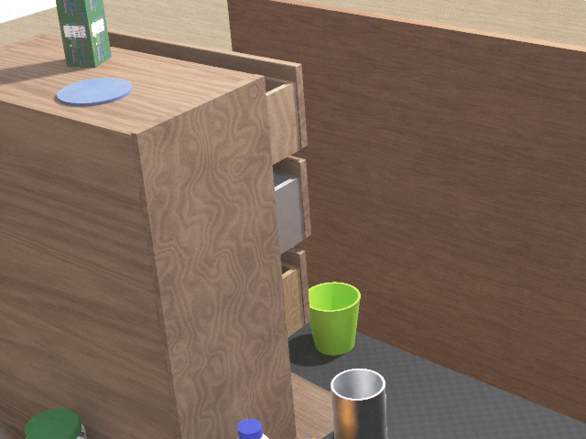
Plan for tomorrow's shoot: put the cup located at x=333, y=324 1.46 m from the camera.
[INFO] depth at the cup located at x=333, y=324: 1.63 m
